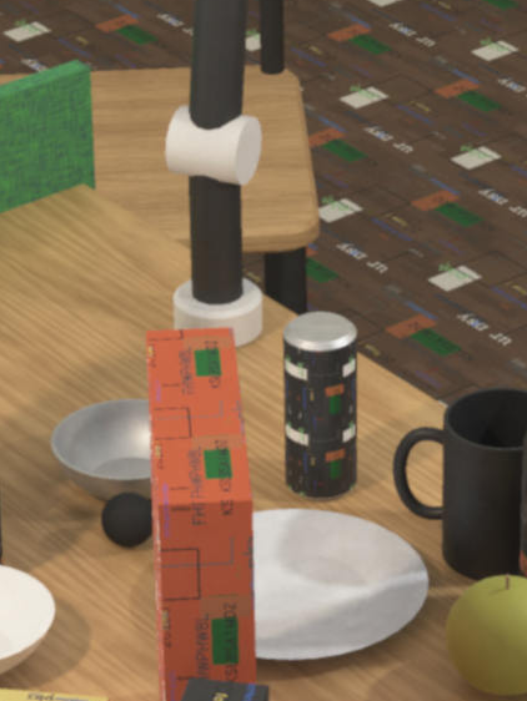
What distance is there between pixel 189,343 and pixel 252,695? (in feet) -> Estimated: 0.9 ft.
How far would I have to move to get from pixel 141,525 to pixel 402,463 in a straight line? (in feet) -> Roughly 0.6 ft in a straight line.
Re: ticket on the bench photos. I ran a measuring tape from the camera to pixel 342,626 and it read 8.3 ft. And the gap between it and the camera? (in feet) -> 8.3 ft.
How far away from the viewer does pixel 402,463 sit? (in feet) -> 8.5 ft from the camera.
